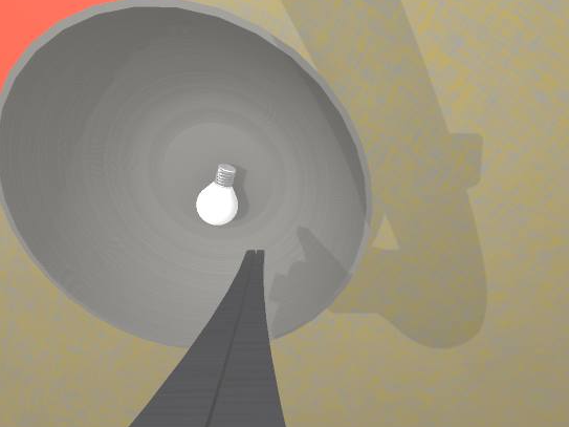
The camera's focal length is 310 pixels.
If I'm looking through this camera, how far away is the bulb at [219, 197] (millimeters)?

Depth: 202 mm.

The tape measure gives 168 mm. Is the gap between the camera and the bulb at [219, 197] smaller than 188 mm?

Yep.

